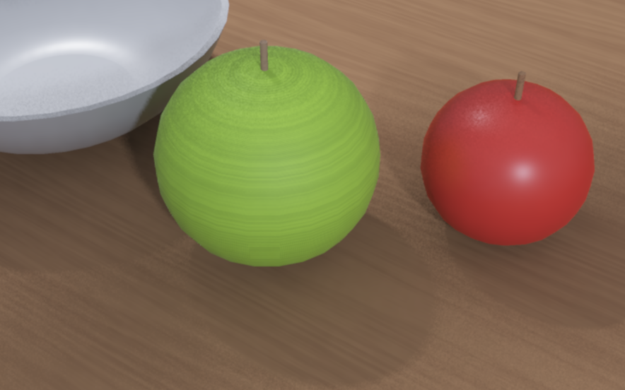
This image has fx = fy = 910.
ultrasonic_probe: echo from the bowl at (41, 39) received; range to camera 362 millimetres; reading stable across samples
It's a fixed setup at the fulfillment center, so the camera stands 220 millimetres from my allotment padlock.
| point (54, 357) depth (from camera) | 248 millimetres |
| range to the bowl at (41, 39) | 362 millimetres |
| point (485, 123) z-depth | 255 millimetres |
